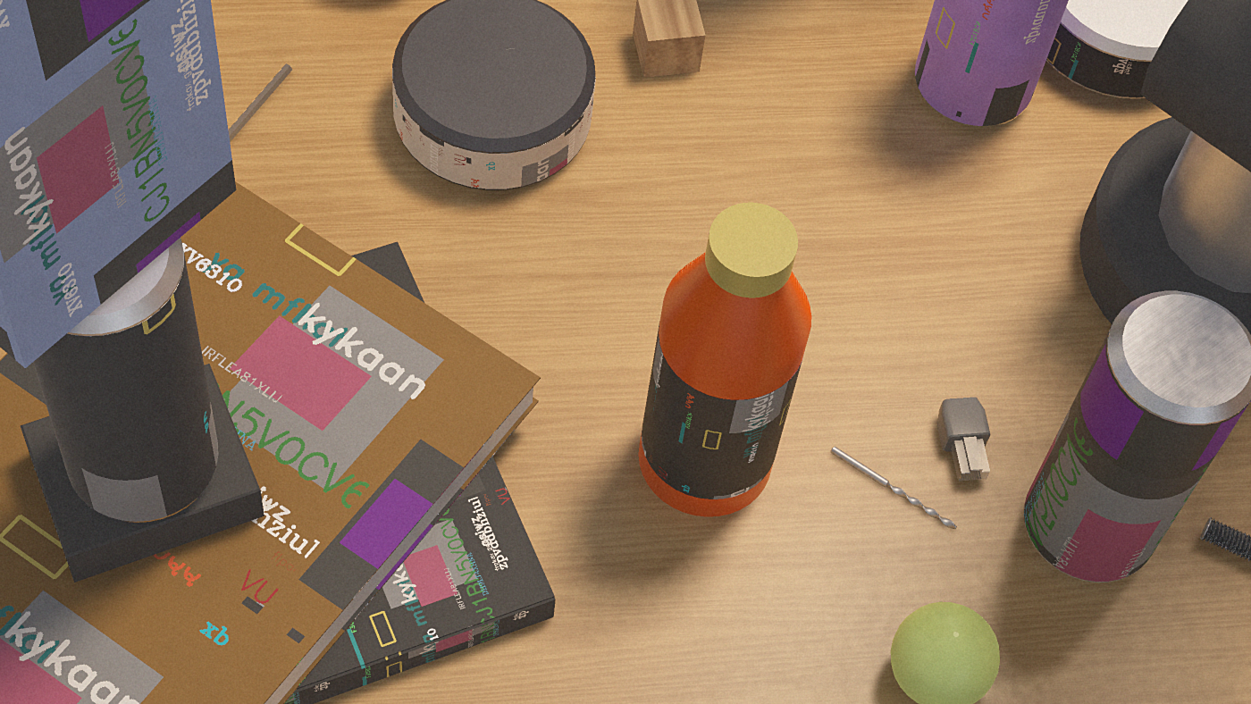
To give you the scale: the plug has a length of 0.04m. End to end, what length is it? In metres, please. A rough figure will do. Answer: 0.04m.
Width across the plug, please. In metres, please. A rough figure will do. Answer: 0.02m.
